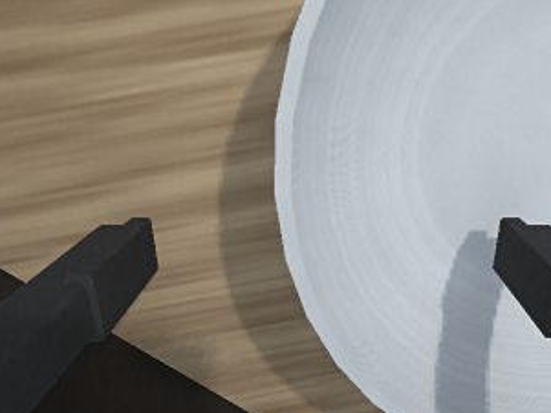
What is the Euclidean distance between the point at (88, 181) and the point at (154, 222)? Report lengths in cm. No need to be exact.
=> 2 cm
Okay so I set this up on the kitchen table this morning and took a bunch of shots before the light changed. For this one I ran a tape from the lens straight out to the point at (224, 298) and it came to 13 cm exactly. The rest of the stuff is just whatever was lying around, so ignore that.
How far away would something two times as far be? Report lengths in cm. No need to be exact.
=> 26 cm
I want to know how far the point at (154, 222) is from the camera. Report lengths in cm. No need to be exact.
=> 12 cm
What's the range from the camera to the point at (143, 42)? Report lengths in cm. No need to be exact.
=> 11 cm
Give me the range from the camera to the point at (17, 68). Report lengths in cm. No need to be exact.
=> 11 cm
